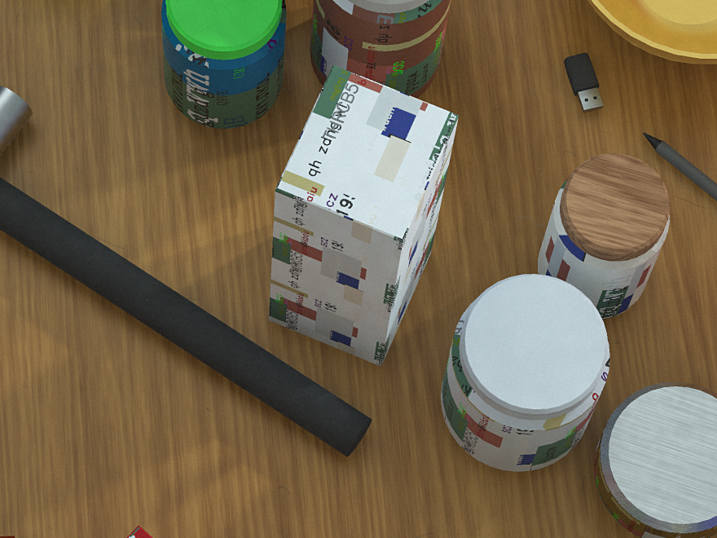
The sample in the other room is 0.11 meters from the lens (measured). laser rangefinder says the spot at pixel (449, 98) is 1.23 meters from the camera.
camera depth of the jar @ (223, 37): 1.14 meters
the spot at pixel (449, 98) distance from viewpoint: 1.23 meters
